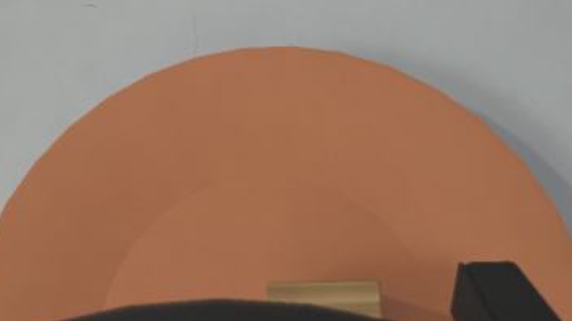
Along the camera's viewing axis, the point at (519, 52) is 0.29 metres out.
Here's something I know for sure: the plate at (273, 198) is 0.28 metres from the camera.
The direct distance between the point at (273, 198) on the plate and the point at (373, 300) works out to 0.07 metres.
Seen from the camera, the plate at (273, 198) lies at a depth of 0.28 metres.
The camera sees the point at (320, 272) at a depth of 0.27 metres.
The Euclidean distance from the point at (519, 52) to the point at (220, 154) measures 0.13 metres.
